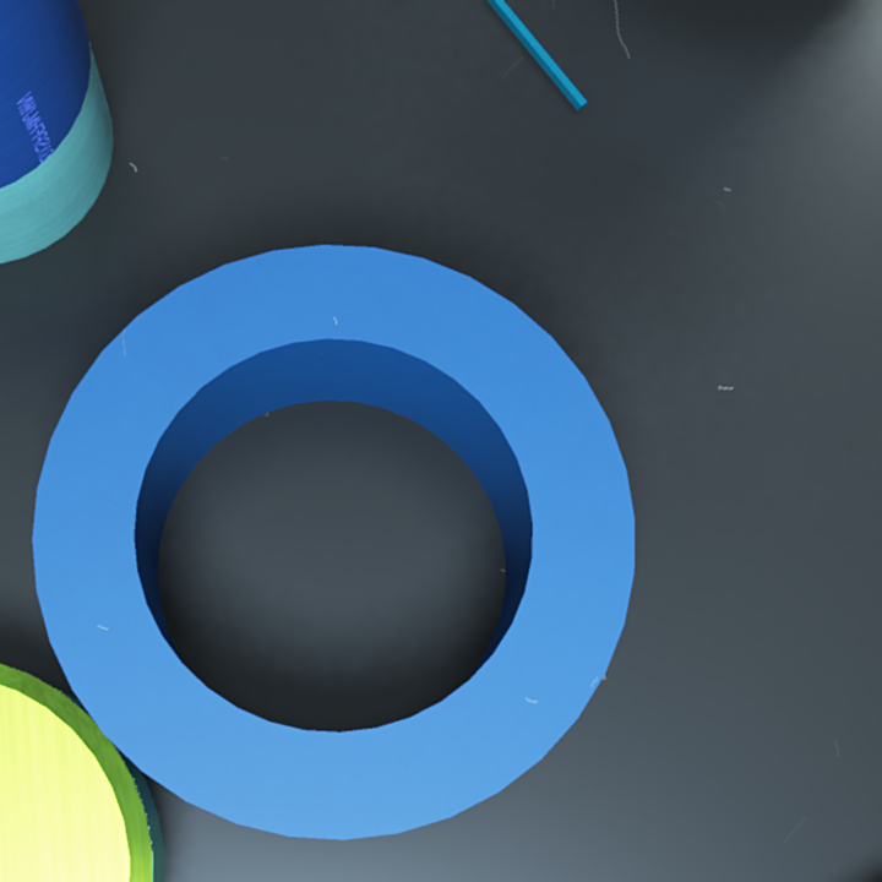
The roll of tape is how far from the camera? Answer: About 33.7 centimeters.
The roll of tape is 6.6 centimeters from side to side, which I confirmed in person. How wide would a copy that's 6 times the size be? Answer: That would be 39.6 centimeters.
